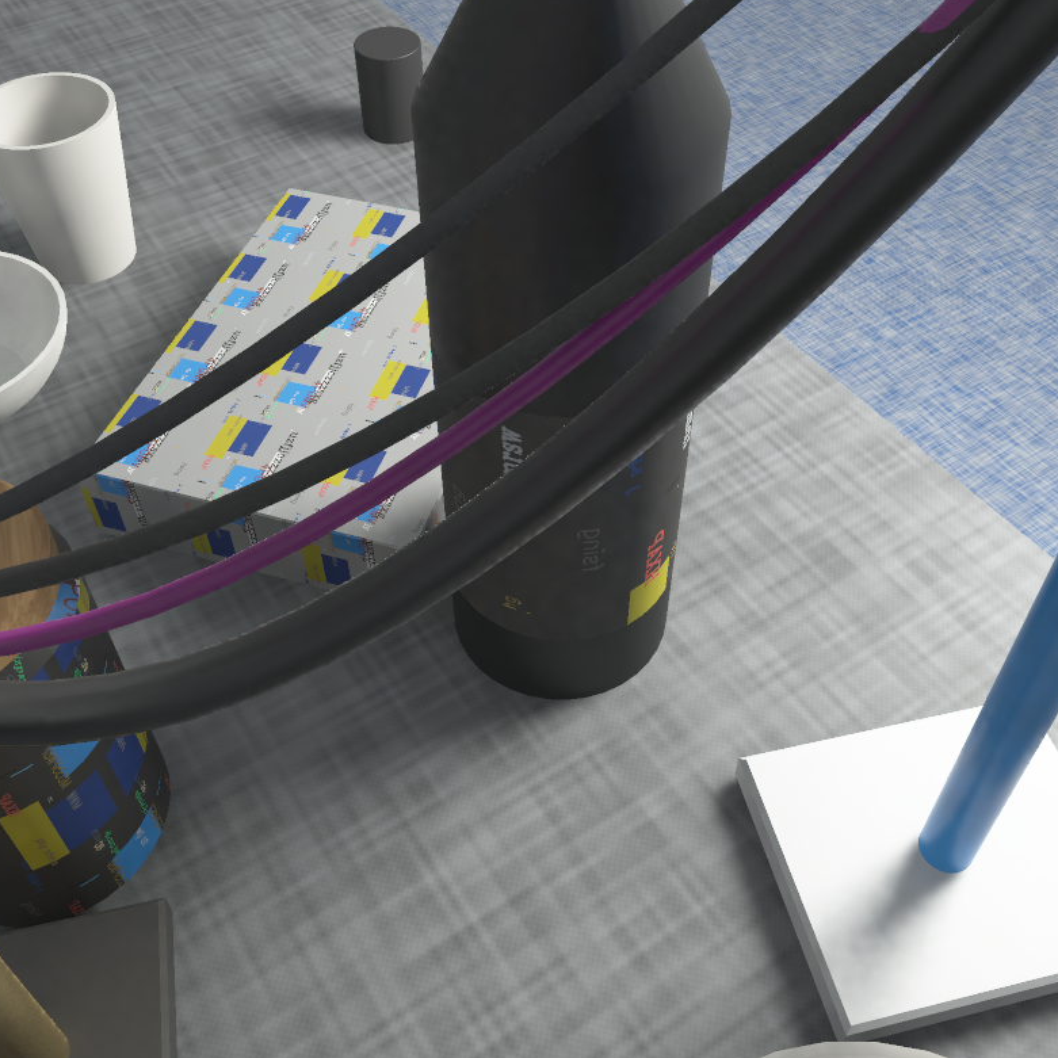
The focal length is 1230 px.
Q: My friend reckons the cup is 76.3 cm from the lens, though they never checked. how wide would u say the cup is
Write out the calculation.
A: Distance from the camera ≈ 61.3 cm
Edges: (10, 205), (120, 145)
Size in the image = sqrt((120 - 10)^2 + (205 - 145)^2) = 125 px
Real size = distance from the camera * size in the image / focal length = 61.3 * 125 / 1230 = 6.2 cm
